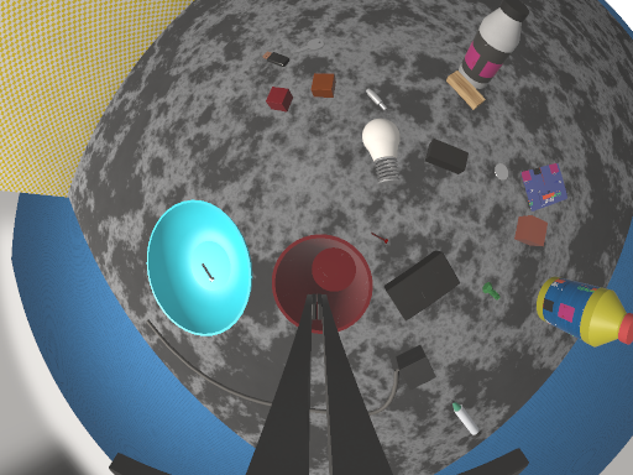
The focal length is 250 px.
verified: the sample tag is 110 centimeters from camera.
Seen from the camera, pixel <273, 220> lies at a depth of 30 centimeters.
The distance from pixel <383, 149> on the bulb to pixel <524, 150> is 22 centimeters.
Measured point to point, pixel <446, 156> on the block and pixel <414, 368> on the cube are 24 centimeters apart.
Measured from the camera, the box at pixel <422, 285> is 24 centimeters away.
